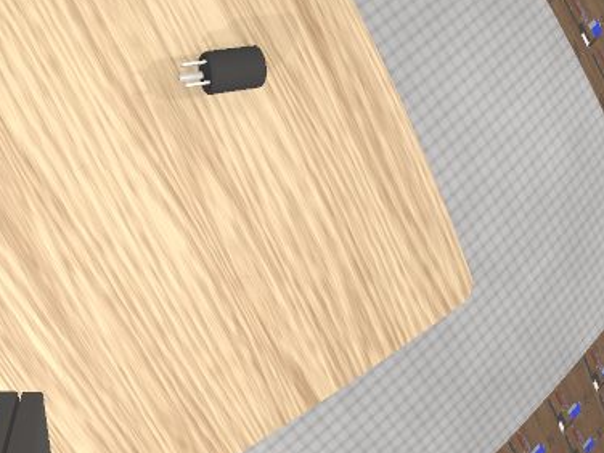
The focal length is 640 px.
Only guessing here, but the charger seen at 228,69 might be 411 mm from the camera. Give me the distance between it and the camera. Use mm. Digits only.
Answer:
367
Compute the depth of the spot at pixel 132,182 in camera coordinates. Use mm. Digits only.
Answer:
381
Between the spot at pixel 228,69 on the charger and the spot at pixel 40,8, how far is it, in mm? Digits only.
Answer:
122
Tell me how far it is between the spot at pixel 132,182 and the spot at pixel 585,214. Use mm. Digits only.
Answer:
397
